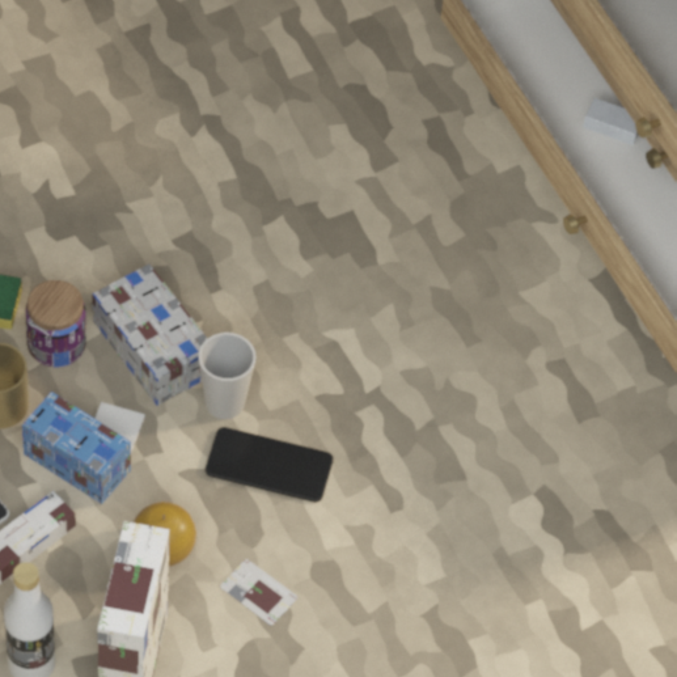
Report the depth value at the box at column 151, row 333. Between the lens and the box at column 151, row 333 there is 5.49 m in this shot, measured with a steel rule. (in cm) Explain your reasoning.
Distance ≈ 549.0 cm (as stated)
So the depth is 549.0 cm.
